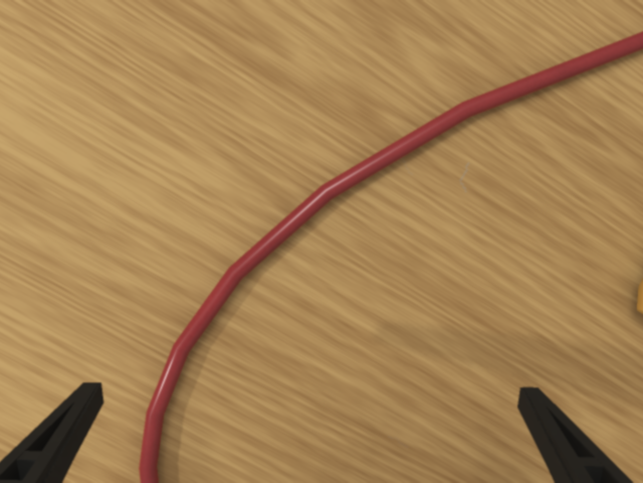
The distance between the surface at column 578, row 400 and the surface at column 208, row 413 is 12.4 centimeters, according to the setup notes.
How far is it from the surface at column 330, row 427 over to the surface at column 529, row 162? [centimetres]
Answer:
10.8 cm
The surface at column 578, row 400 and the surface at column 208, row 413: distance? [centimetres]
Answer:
12.4 cm
